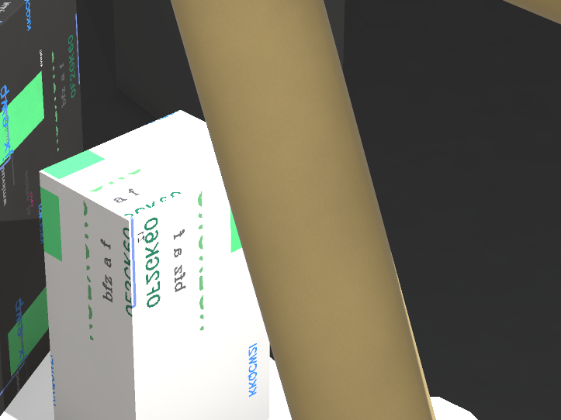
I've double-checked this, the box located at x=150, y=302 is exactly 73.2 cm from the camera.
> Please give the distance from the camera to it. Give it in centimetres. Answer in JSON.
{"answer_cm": 73.2}
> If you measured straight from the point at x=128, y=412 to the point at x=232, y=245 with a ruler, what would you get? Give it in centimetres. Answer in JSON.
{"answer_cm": 7.4}
